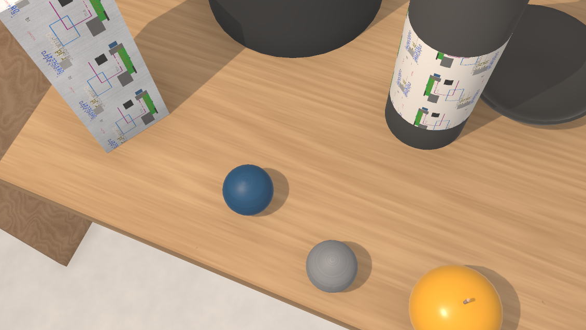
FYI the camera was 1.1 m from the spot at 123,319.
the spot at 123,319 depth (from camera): 1.1 m
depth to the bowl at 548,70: 0.5 m
